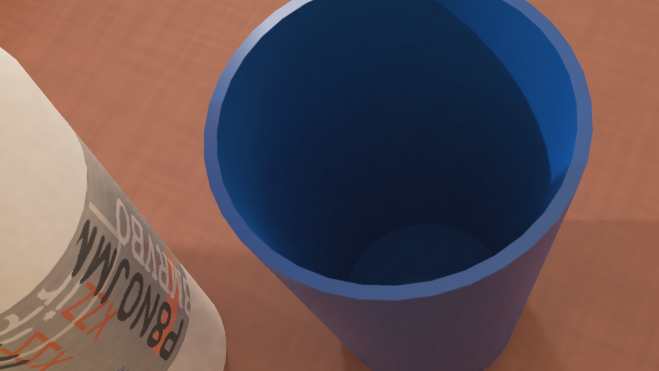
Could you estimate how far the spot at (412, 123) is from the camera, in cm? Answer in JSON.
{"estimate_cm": 25.1}
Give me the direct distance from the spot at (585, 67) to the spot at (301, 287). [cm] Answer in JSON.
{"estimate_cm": 18.2}
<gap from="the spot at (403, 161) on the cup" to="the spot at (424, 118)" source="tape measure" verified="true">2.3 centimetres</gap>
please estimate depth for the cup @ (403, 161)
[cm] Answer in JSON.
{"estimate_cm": 28}
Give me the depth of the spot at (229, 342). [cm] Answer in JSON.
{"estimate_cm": 30.7}
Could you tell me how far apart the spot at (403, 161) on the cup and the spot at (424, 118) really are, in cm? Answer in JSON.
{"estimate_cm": 2.3}
